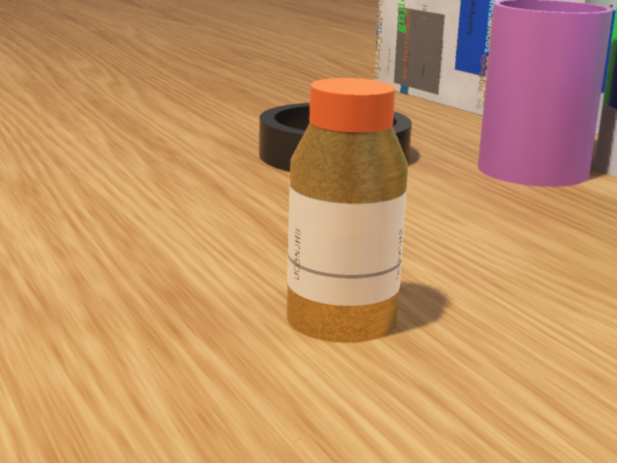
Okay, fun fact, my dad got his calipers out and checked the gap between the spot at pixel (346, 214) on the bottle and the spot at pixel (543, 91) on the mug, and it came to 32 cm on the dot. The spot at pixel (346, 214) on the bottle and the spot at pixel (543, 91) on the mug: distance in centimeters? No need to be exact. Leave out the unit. 32
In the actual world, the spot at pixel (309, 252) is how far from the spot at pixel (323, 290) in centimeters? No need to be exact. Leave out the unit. 2
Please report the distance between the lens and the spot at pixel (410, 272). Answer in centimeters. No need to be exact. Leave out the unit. 55
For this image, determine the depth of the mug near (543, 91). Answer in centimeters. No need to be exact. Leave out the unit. 69
